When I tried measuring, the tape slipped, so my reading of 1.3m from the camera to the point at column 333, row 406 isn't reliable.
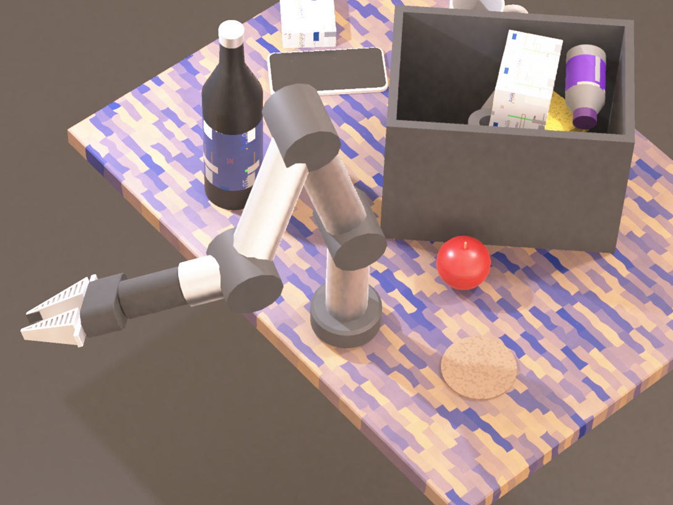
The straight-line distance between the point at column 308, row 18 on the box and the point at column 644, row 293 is 0.61m.
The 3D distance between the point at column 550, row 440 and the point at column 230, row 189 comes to 0.53m.
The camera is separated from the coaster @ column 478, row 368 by 3.08m.
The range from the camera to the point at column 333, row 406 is 3.94m.
